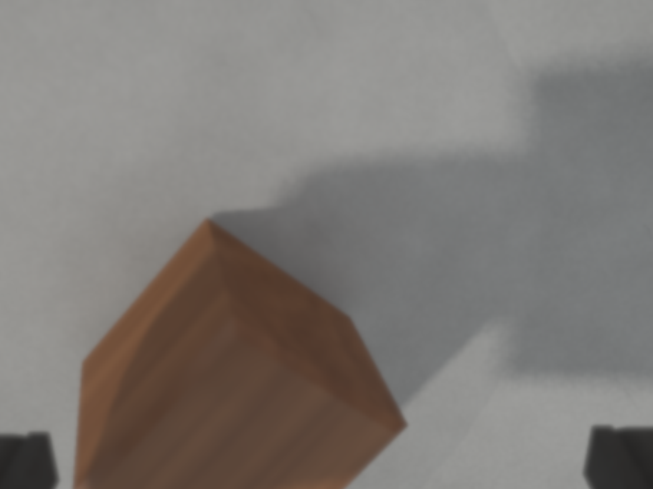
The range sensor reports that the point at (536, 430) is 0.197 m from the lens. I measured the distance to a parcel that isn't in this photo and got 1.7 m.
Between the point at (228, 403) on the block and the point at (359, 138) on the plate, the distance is 0.063 m.
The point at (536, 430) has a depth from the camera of 0.197 m.
